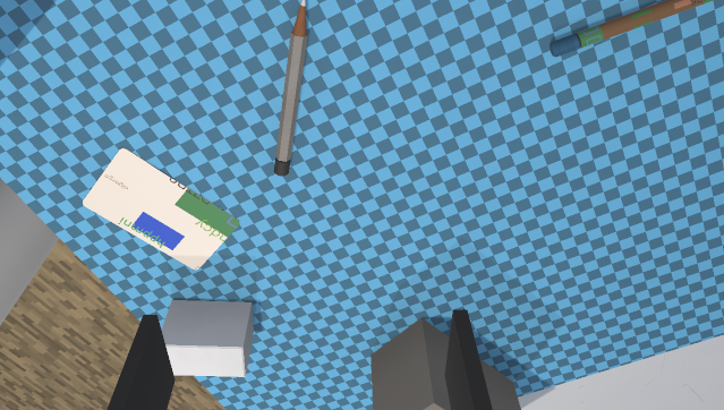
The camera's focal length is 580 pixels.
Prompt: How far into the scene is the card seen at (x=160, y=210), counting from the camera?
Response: Roughly 14.5 inches from the viewpoint.

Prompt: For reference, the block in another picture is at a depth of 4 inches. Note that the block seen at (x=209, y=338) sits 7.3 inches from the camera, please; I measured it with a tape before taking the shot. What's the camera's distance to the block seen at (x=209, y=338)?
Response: The answer is 7.3 inches.

